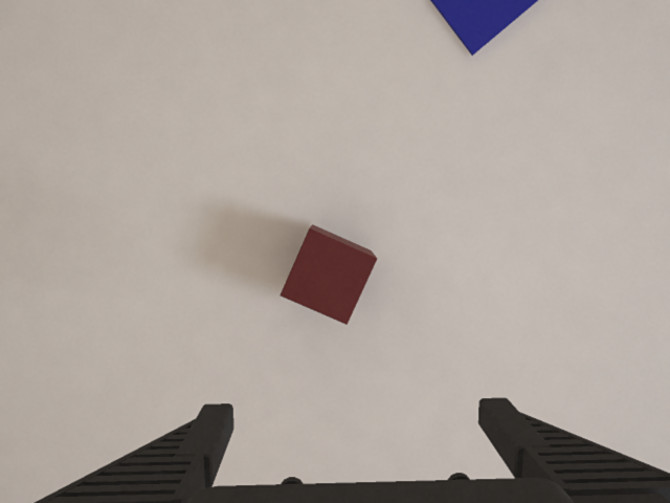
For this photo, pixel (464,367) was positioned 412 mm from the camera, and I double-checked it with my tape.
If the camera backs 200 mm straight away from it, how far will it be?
That would be 612 mm.
